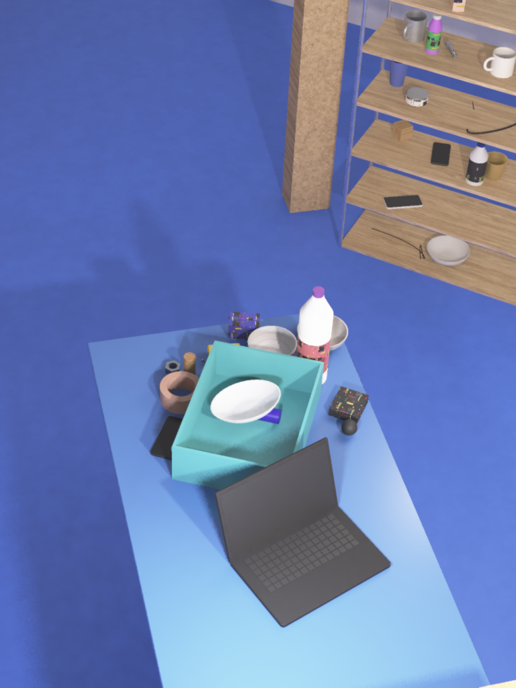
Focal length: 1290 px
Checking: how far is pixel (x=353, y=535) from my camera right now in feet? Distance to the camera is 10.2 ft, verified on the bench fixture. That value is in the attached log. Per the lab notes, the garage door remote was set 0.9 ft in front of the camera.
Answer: 10.2 ft
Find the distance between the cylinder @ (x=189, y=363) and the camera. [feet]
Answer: 11.3 ft
